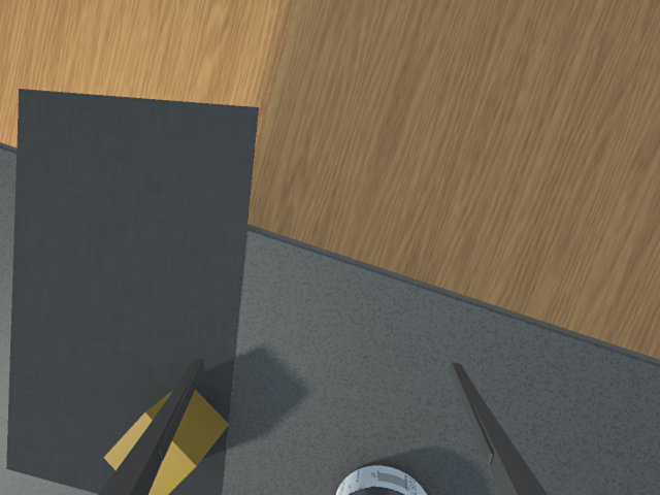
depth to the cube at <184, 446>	11.3 inches
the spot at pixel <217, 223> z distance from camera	12.8 inches
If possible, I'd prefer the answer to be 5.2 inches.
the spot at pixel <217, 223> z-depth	12.8 inches
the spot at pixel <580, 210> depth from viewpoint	41.7 inches
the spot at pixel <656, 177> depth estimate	40.2 inches
